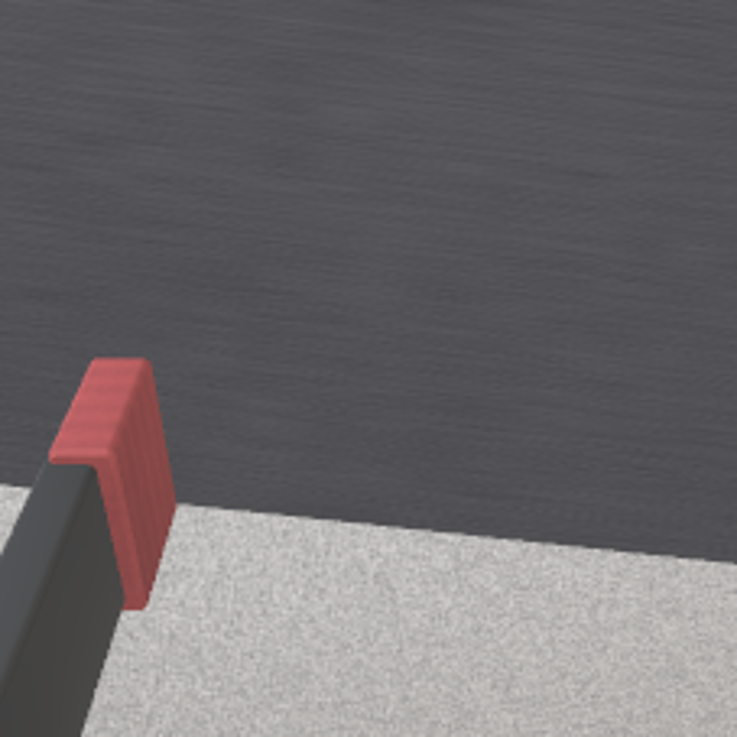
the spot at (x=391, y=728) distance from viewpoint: 1966 mm.
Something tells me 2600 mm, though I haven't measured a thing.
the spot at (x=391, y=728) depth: 1966 mm.
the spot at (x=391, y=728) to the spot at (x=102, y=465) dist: 1950 mm.
